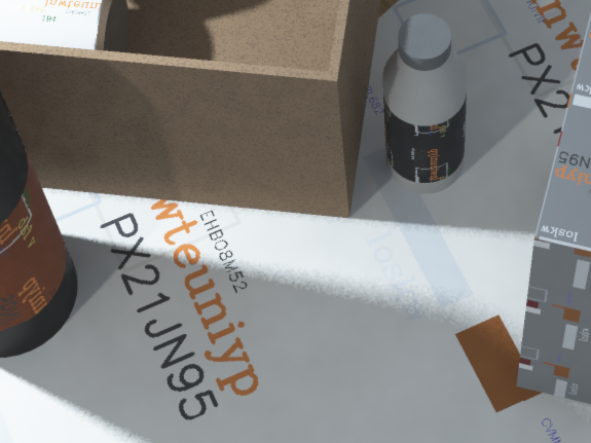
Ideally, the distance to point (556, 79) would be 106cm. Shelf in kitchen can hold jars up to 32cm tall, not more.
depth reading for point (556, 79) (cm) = 115
